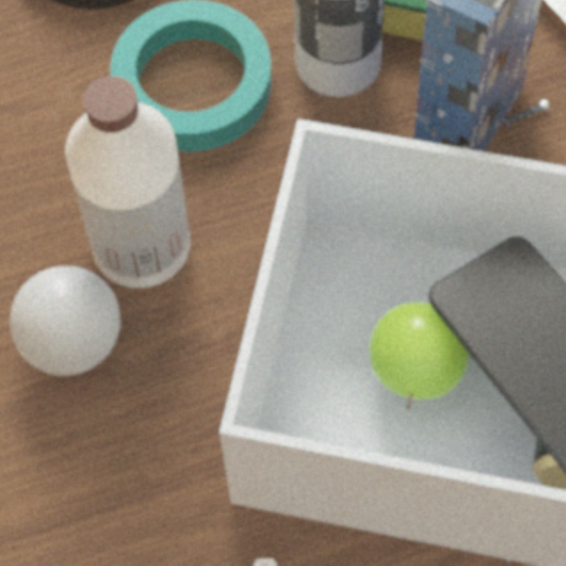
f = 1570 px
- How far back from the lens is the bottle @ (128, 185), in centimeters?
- 90.3 cm
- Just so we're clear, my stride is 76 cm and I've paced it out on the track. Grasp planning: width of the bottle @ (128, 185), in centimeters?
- 6.1 cm
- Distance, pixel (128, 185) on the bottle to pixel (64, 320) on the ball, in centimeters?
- 9.5 cm
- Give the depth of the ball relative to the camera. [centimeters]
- 93.1 cm
